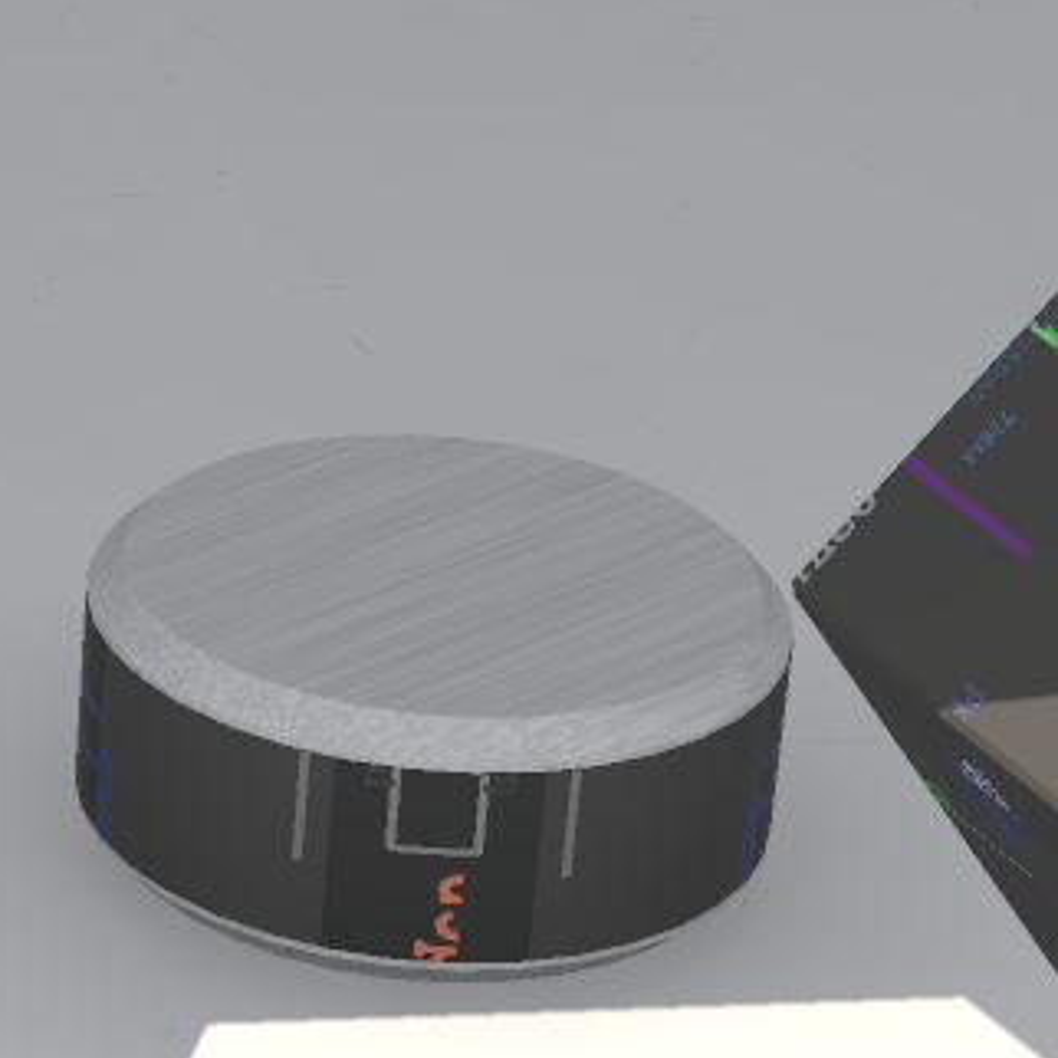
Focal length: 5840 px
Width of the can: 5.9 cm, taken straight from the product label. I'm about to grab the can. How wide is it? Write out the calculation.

True size ≈ 5.9 cm (given)
Answer: 5.9 cm
